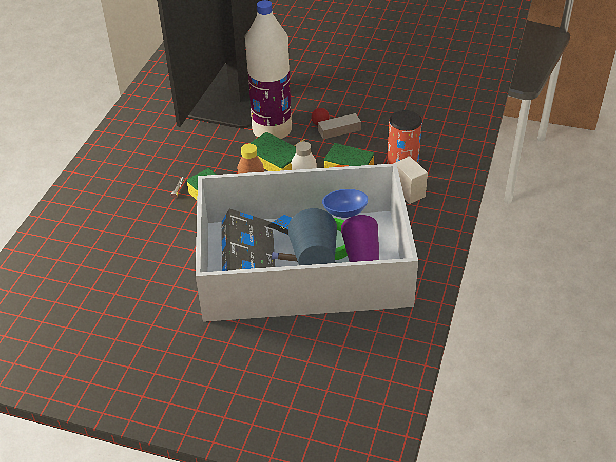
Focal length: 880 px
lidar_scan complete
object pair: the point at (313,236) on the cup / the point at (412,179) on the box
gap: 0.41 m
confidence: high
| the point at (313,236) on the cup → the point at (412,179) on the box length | 0.41 m |
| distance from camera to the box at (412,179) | 2.43 m |
